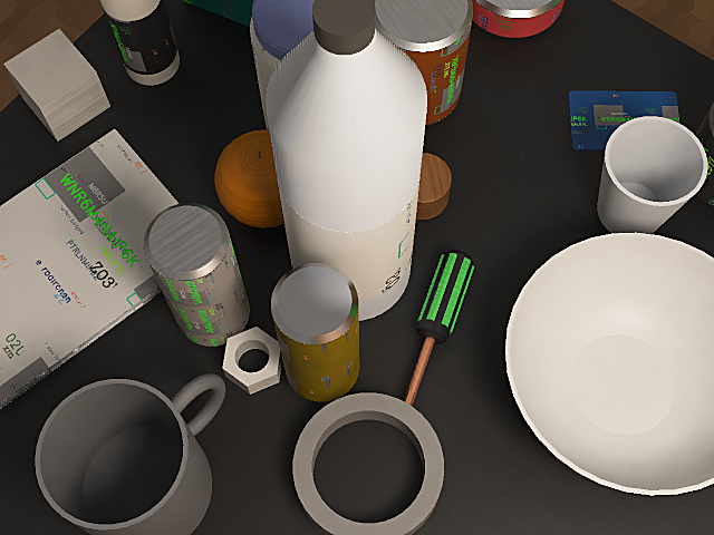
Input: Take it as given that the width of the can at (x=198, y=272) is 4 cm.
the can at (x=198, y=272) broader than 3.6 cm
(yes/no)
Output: yes
